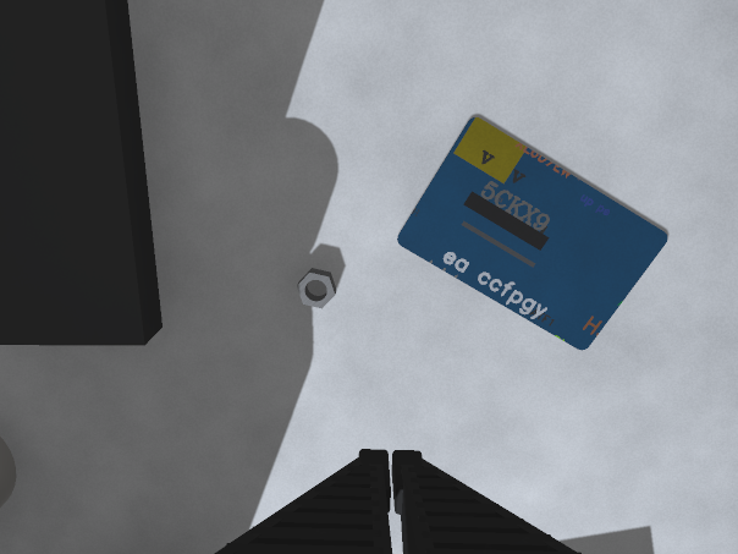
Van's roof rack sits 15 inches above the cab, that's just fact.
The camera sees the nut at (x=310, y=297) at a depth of 9.7 inches.
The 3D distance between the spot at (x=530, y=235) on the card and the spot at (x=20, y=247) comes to 7.2 inches.
